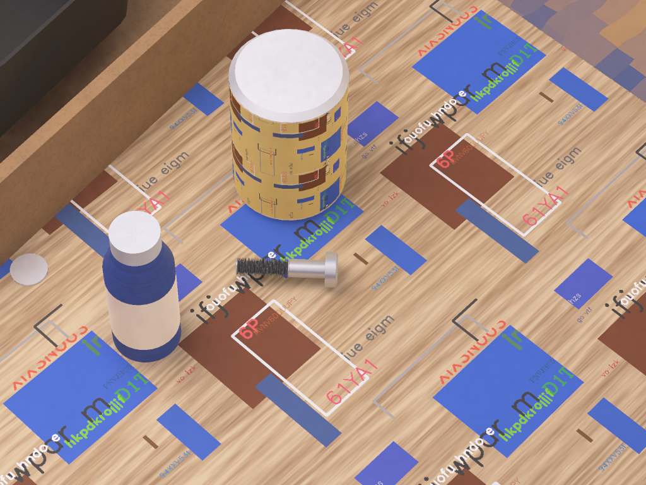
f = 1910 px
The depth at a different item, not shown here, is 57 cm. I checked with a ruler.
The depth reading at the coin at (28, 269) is 121.5 cm.
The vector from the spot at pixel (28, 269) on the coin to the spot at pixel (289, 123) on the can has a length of 19.9 cm.
